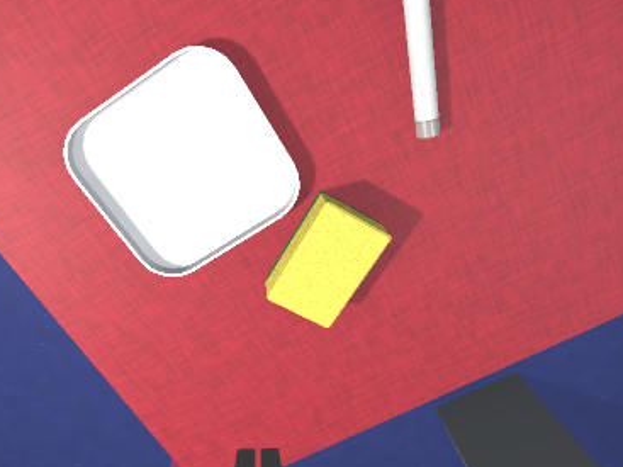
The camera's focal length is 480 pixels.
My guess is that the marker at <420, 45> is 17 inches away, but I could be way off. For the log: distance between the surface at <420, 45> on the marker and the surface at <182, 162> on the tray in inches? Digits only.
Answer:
7.7
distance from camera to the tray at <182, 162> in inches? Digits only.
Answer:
14.9
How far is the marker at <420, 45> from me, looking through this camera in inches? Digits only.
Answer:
14.3
